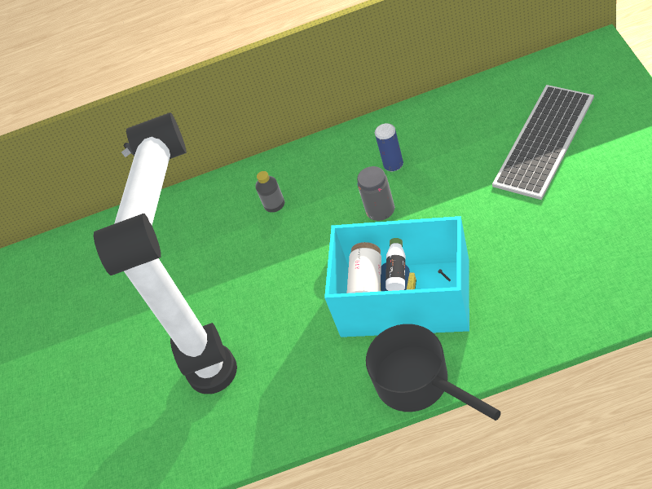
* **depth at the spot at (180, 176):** 2.7 m
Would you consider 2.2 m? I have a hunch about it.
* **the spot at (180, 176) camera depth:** 2.7 m
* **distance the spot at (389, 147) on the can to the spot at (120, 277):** 0.8 m
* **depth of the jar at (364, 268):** 2.2 m
